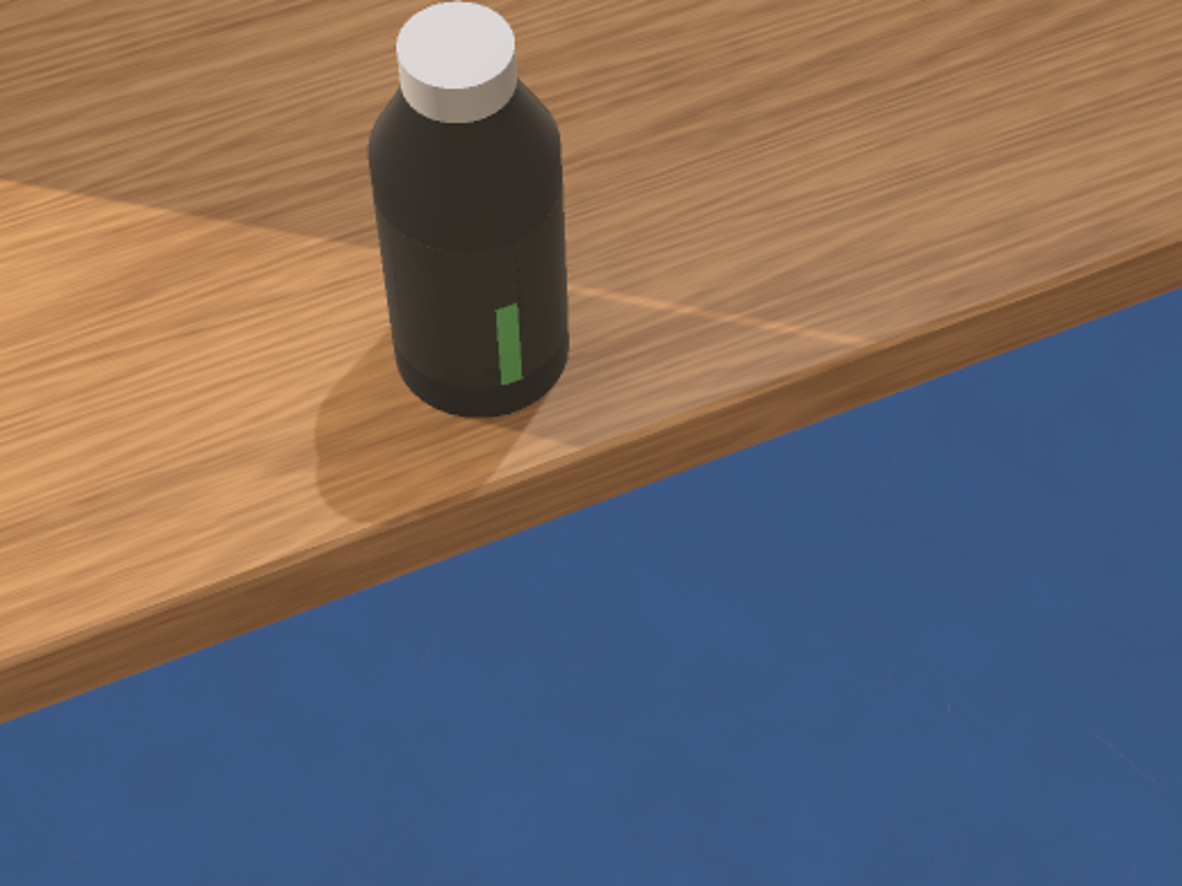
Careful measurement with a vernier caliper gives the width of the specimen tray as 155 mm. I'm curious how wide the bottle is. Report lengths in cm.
roughly 5 cm

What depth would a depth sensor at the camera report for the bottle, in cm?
roughly 67.8 cm

